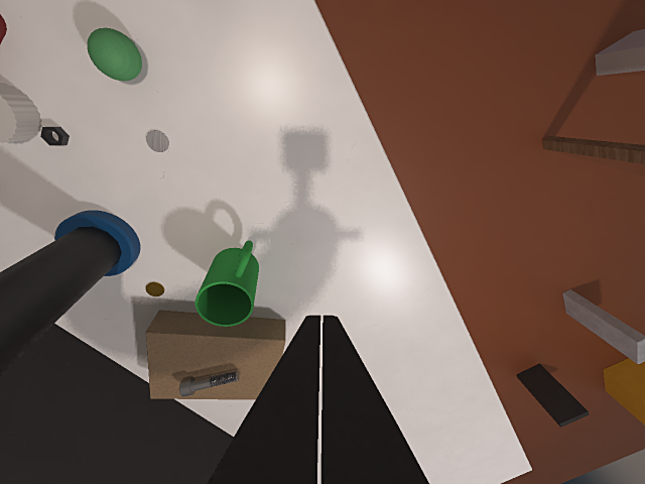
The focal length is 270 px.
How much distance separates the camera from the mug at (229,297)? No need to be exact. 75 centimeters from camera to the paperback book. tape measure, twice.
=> 39 centimeters
